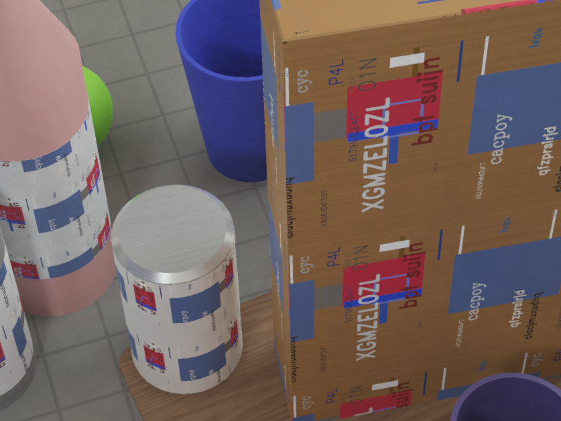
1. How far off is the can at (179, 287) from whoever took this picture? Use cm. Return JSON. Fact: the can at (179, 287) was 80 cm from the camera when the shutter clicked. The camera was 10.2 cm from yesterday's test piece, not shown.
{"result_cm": 80}
